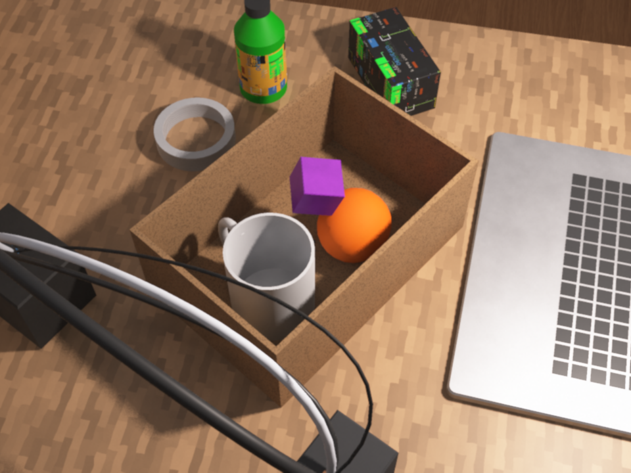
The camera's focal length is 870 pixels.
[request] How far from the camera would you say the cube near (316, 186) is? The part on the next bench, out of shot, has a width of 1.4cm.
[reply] About 87.3cm
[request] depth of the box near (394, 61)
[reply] About 105.1cm
